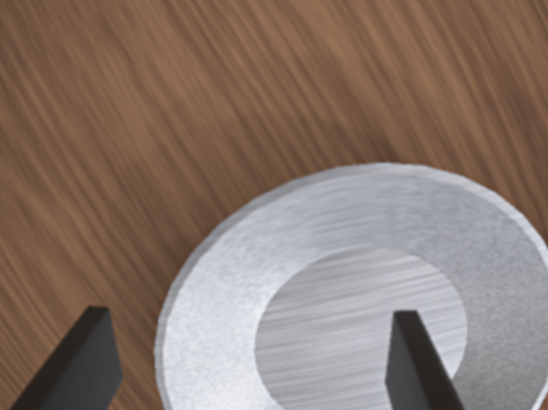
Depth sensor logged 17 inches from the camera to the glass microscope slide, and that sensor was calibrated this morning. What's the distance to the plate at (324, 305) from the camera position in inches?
6.4
